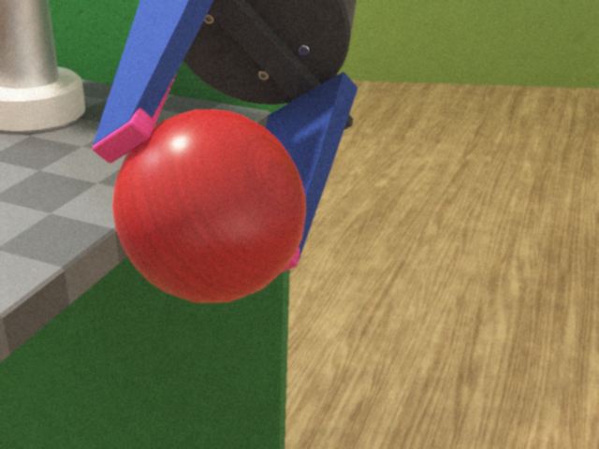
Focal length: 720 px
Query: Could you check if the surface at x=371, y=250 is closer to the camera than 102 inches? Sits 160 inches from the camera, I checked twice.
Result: no
